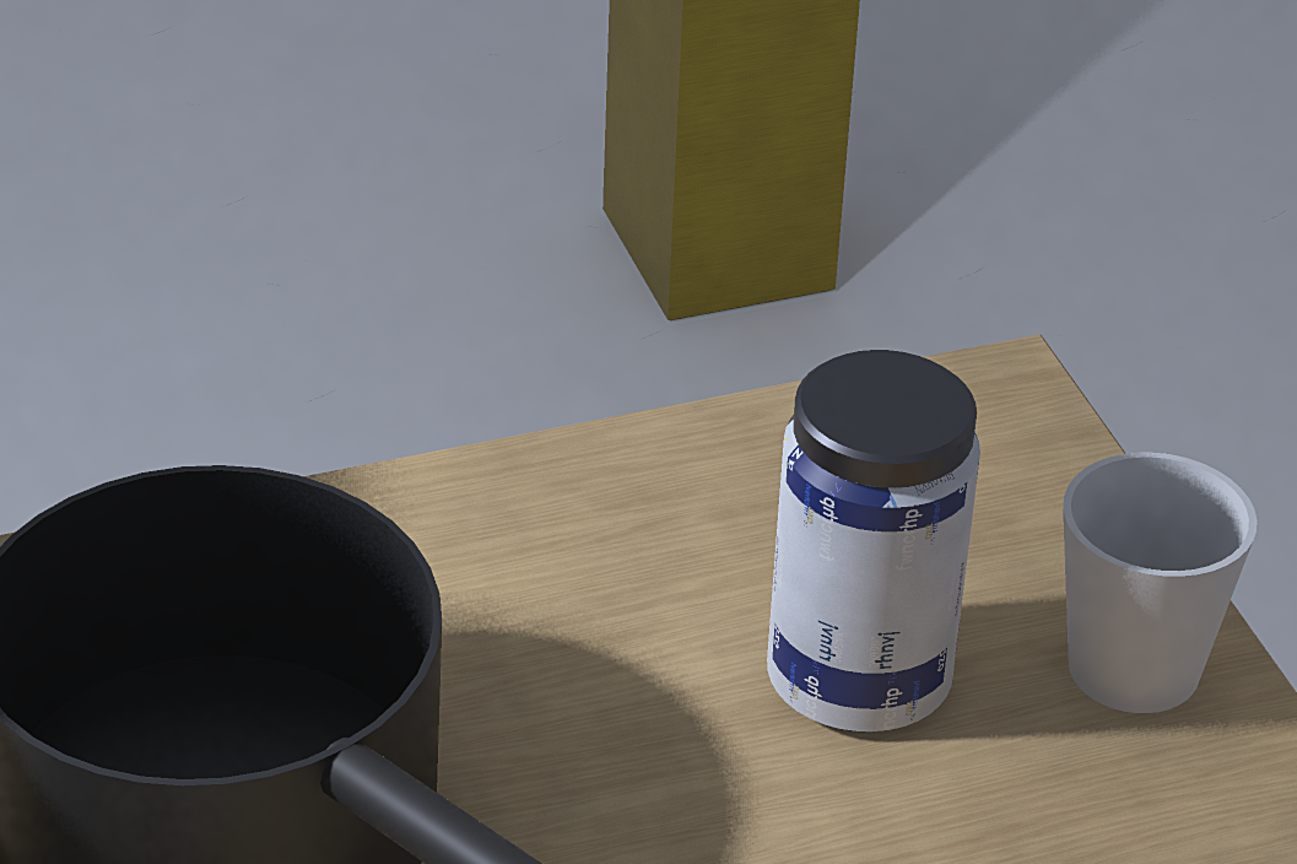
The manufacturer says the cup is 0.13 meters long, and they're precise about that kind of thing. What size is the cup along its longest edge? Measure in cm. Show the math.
Real size = 13.0 cm (as stated)
Answer: 13.0 cm
